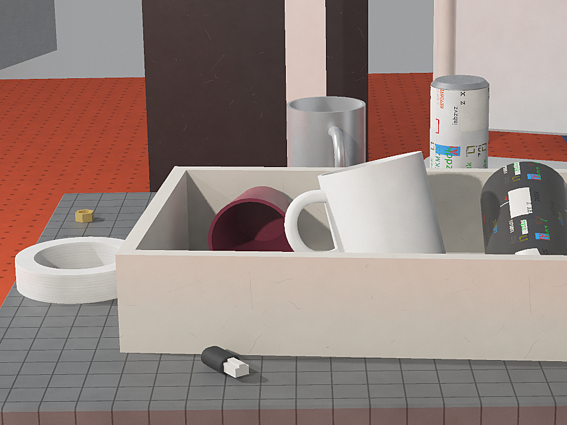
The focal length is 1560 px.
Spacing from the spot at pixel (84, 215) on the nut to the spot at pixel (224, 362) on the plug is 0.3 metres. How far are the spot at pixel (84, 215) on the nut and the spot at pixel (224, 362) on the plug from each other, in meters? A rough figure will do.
The stated value is 0.3 metres.
